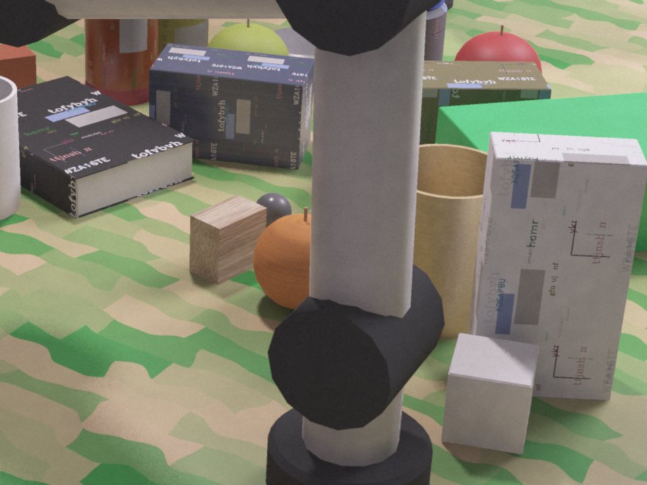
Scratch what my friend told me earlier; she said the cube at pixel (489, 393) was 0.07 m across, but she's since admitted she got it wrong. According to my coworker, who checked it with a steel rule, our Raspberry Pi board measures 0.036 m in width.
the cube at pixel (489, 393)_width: 0.051 m
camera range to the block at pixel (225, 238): 1.124 m
